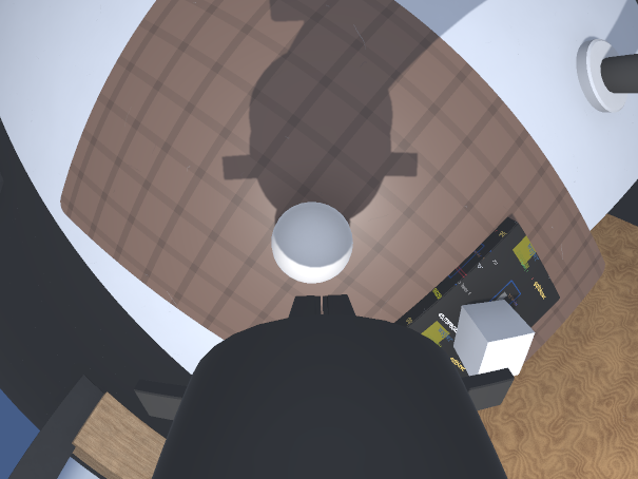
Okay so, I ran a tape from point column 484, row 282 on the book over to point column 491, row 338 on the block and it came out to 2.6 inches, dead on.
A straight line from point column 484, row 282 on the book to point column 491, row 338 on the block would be 2.6 inches long.
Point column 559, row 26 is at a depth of 7.6 inches.
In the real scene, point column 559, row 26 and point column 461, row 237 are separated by 11 inches, point to point.
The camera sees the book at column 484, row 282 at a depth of 10.7 inches.
